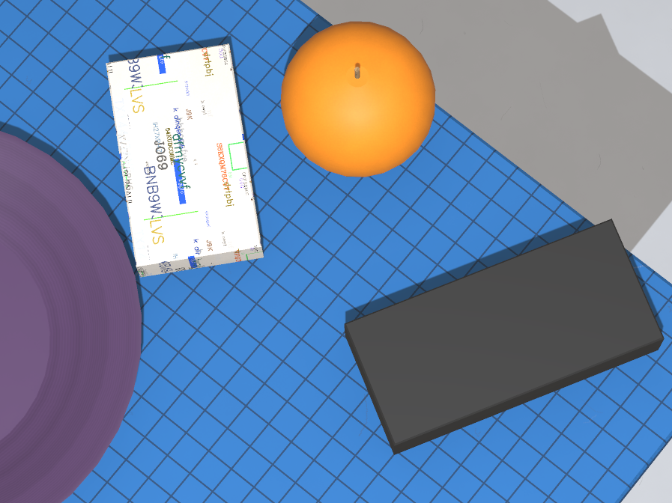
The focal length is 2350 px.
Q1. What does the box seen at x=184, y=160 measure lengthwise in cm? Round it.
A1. 11 centimetres

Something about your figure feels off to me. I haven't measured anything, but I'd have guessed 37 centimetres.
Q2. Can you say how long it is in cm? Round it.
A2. 11 centimetres

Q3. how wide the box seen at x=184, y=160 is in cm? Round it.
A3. 6 centimetres

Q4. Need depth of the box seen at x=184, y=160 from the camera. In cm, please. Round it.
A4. 118 centimetres

